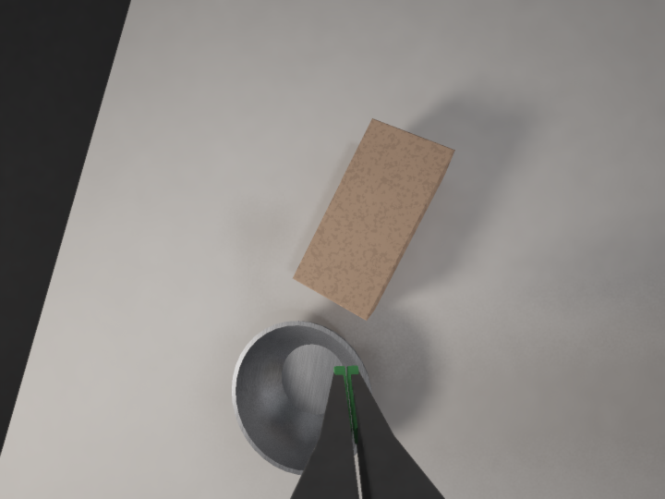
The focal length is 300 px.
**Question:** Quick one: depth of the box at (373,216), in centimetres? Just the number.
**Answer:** 18

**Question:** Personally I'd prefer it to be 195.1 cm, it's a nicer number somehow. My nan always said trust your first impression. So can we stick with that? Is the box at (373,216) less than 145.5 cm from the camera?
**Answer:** Yes

